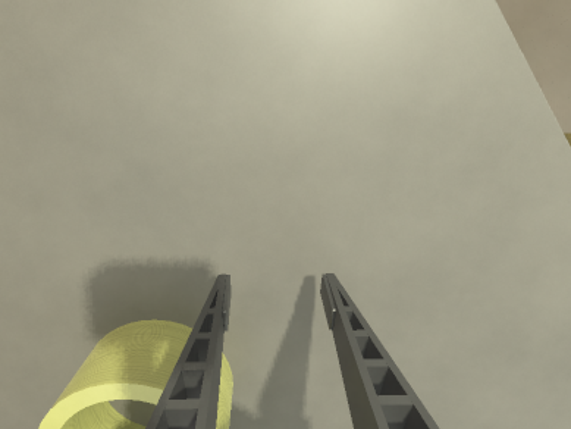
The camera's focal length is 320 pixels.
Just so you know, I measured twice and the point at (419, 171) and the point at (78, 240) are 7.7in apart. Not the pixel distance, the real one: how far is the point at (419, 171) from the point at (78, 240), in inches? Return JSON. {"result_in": 7.7}
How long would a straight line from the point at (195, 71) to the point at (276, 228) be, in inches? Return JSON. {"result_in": 3.7}
